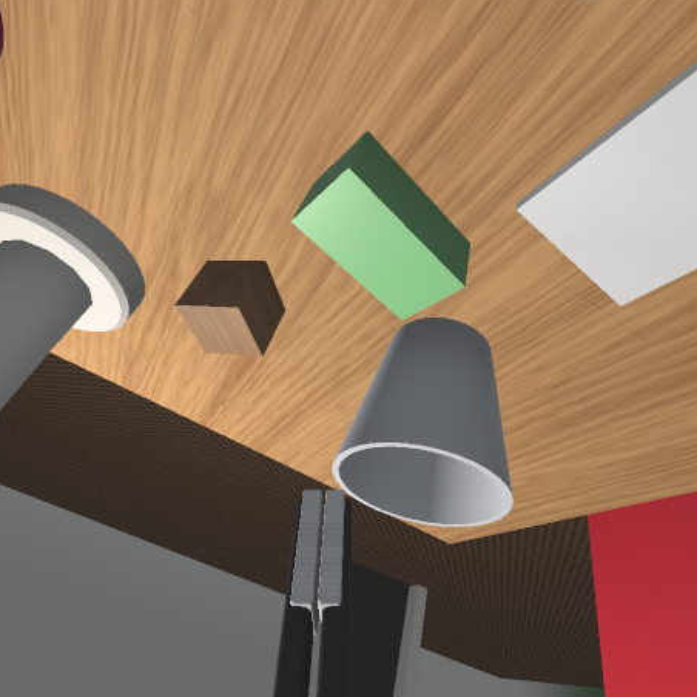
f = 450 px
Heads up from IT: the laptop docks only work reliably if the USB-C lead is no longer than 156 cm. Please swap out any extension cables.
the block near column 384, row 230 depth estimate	16 cm.
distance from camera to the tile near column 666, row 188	15 cm.
